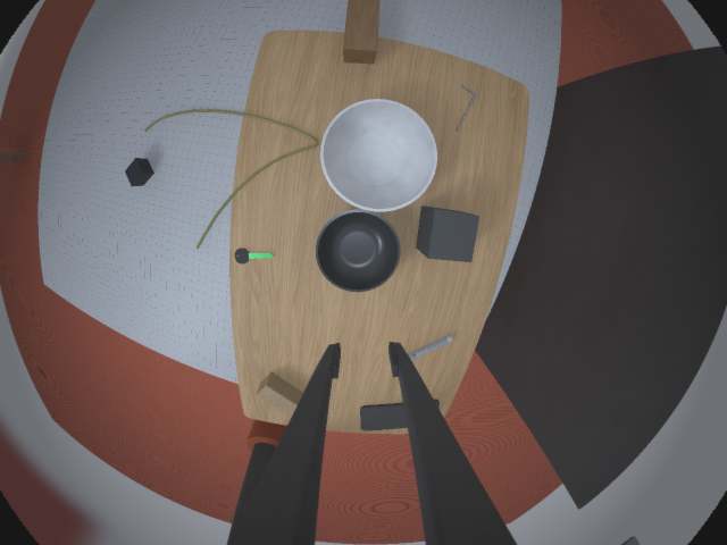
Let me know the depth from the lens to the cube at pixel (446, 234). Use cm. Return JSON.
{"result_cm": 27.5}

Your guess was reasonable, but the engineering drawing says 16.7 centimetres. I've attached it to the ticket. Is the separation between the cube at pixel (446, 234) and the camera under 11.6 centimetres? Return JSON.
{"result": false}

